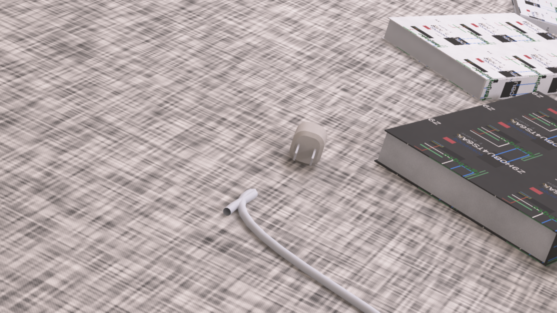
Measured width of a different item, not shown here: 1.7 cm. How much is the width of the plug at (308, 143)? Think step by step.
Distance from the camera ≈ 103.9 cm
Opposite edges: (293, 138), (323, 148)
Size in the image = √((323 − 293)² + (148 − 138)²) = 32 px
Focal length ≈ 1400 px
Real size = distance from the camera × size in the image ÷ focal length = 103.9 × 32 ÷ 1400 = 2.4 cm
